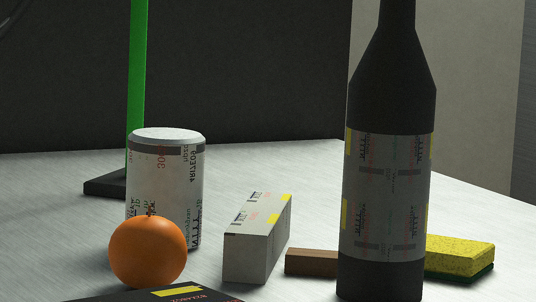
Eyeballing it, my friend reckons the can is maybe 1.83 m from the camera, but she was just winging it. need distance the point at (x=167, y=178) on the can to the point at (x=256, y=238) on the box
0.13 m
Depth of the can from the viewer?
1.54 m
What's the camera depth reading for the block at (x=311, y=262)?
1.5 m
